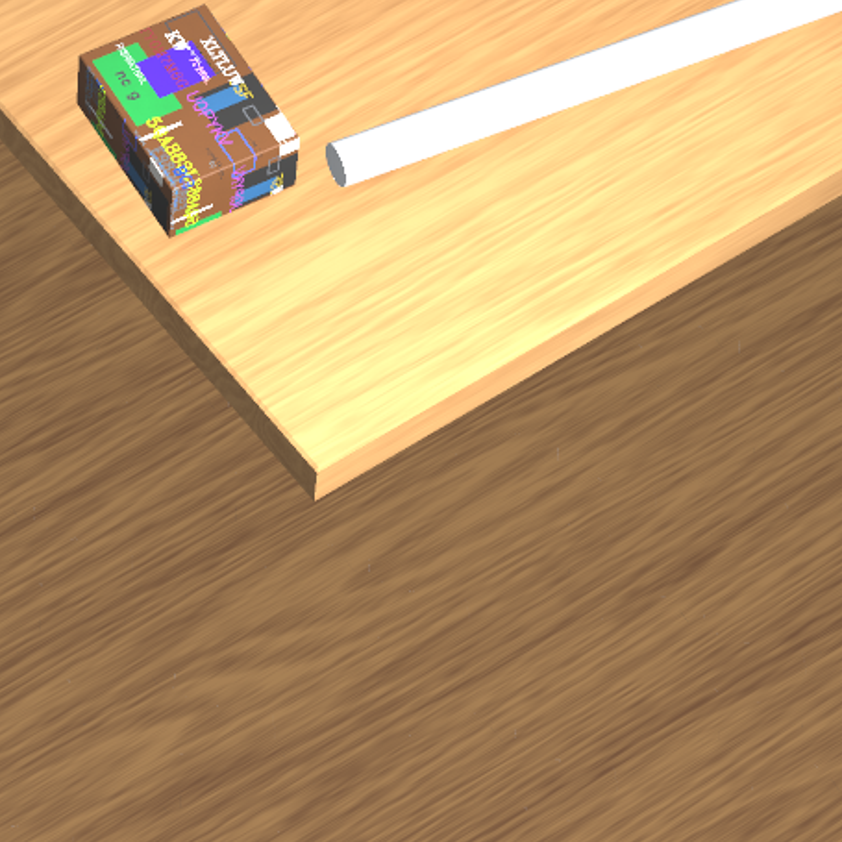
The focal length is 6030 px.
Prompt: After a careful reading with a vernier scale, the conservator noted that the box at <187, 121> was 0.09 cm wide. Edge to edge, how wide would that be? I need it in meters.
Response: 0.09 cm can't be right. It looks like about 0.09 m.

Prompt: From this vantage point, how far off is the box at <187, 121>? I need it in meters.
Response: Roughly 3.17 m from the viewpoint.

